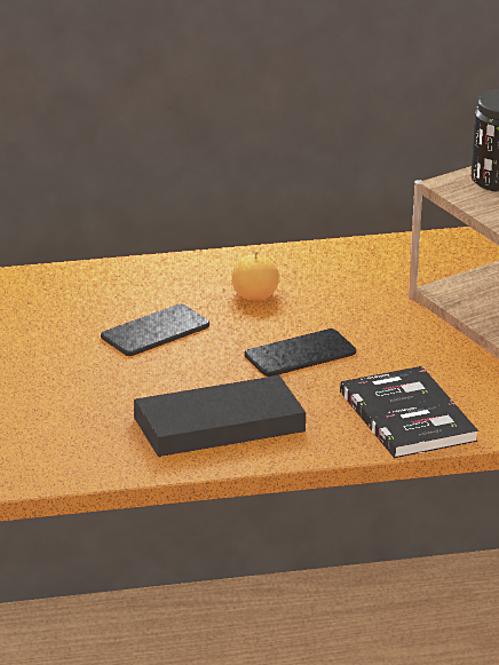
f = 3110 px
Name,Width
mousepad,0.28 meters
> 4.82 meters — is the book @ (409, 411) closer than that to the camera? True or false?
true
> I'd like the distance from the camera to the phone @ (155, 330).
about 4.3 meters
